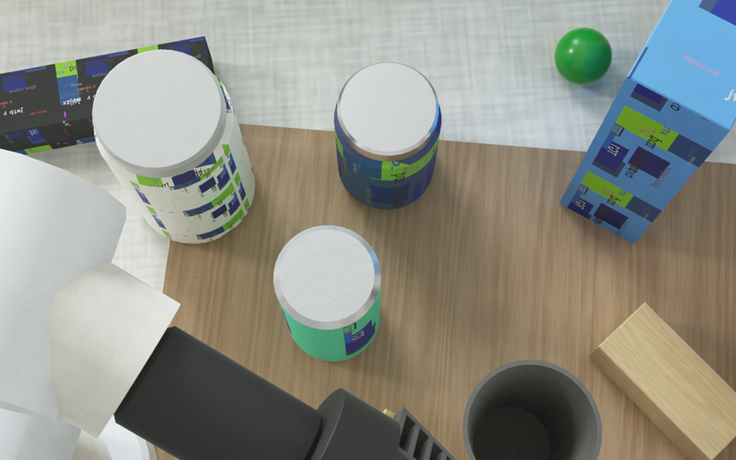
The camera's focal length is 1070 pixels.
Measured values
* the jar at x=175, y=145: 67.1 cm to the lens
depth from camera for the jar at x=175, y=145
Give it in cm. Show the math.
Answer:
Depth = 67.1 cm, as given
There's nothing to calculate: the depth is 67.1 cm.
